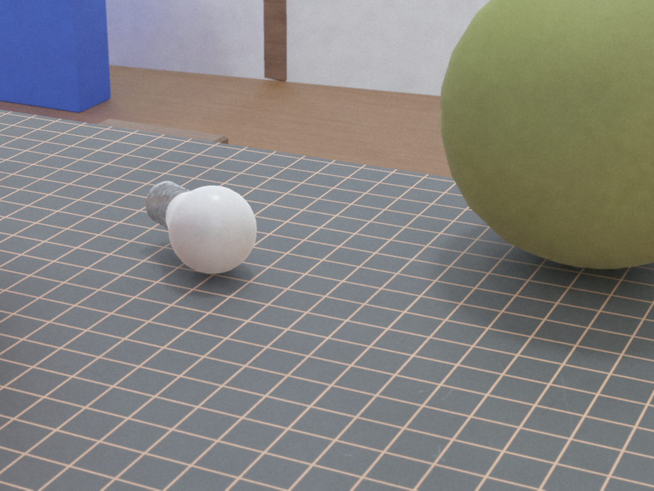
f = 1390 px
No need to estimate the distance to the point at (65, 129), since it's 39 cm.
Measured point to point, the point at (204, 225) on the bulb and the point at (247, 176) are 7 cm apart.
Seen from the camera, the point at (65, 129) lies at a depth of 39 cm.
